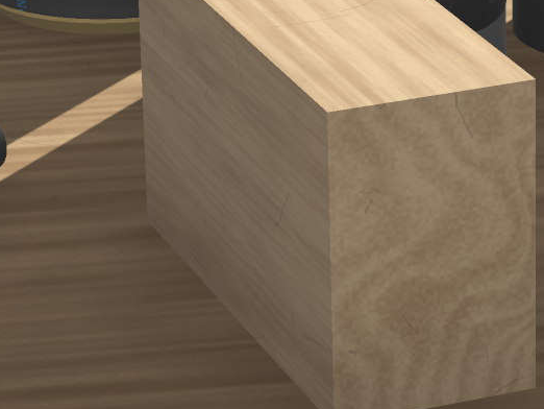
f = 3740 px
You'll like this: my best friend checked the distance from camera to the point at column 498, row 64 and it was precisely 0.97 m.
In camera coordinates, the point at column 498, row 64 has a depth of 0.97 m.
